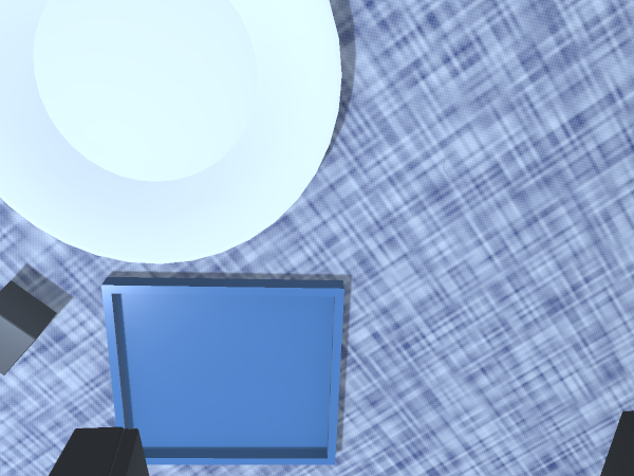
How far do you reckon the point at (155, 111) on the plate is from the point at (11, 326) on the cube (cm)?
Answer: 14.5 centimetres
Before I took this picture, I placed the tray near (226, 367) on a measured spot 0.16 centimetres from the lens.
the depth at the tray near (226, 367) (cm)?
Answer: 0.16 centimetres can't be right. It looks like about 39 centimetres.
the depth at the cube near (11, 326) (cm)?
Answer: 34.1 centimetres
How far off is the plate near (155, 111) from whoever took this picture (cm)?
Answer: 33 centimetres
